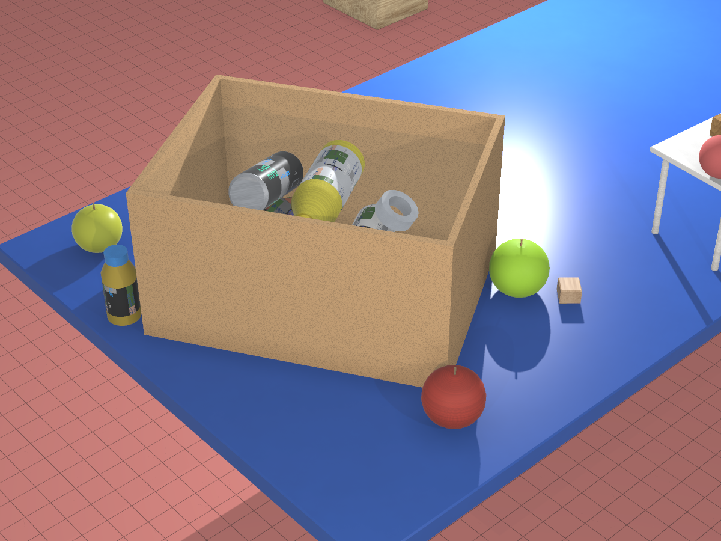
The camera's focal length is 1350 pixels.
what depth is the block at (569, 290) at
Estimated at 1.78 m.
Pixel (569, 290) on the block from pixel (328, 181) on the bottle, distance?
Somewhere around 0.35 m.
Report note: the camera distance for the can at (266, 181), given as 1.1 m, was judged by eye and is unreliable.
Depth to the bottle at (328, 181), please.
It's 1.7 m away.
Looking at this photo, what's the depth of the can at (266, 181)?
It's roughly 1.66 m from the lens.
